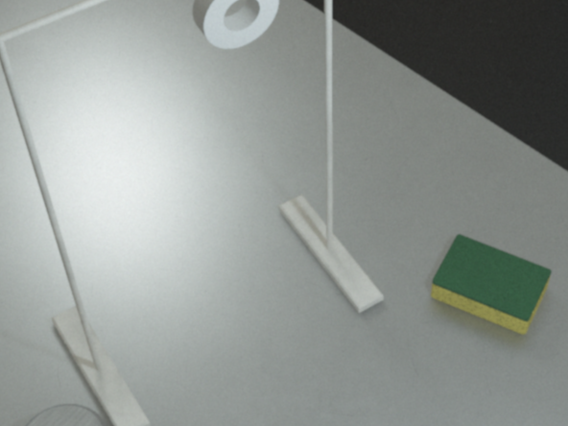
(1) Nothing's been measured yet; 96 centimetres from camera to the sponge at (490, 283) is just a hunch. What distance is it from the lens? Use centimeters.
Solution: 120.2
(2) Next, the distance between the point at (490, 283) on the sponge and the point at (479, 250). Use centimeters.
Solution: 4.2
